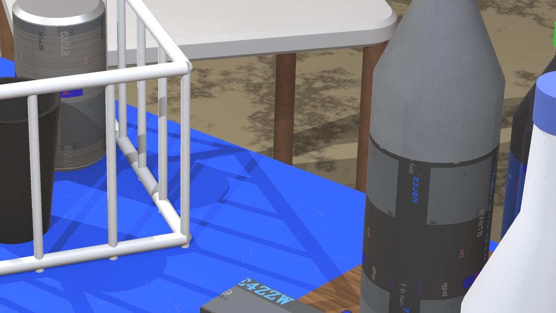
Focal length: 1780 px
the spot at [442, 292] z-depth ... 1045 millimetres
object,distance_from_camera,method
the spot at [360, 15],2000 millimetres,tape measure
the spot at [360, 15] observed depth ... 2000 millimetres
